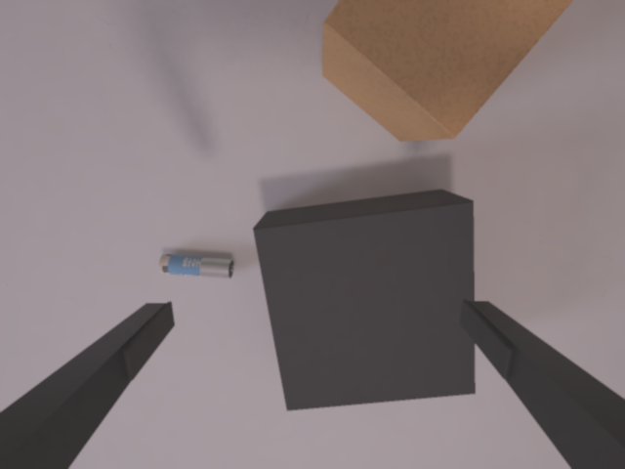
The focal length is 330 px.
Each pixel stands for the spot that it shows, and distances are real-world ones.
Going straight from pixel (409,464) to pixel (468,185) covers 24.5 centimetres.
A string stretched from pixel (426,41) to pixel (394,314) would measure 14 centimetres.
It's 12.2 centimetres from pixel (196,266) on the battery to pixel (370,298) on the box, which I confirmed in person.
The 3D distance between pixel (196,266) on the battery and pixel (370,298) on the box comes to 12.2 centimetres.
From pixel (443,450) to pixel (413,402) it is 5.8 centimetres.
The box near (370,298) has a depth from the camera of 19.3 centimetres.
